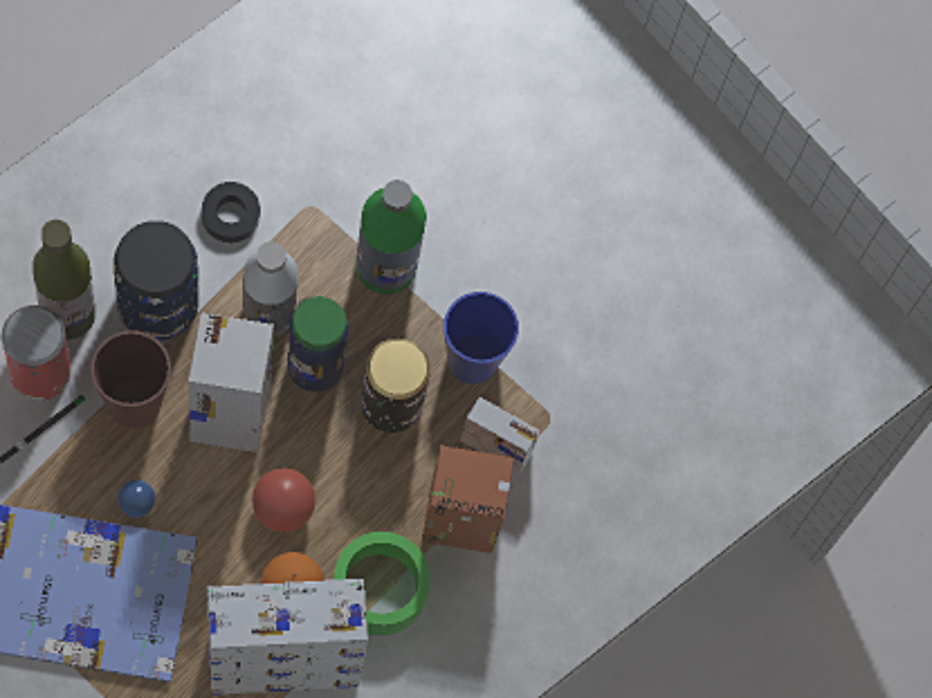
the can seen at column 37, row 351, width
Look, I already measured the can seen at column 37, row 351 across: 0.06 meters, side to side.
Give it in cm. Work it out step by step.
Physical size ≈ 6.0 cm (your figure)
No estimate is needed, so the answer is 6.0 cm.
